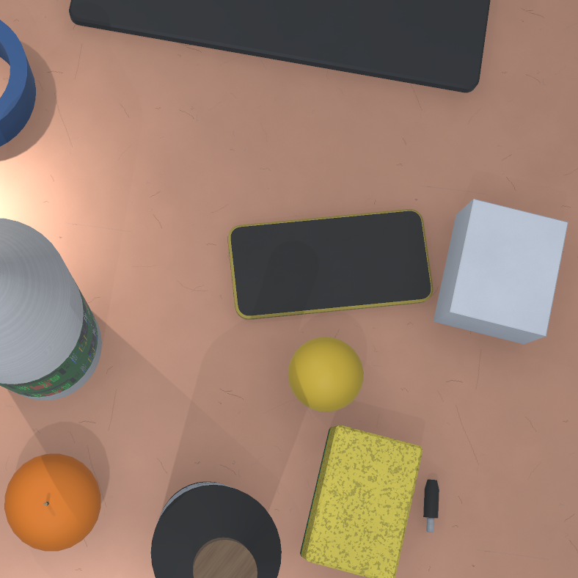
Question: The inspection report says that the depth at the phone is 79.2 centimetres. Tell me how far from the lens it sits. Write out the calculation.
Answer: Depth = 79.2 cm (given)
Answer: 79.2 cm
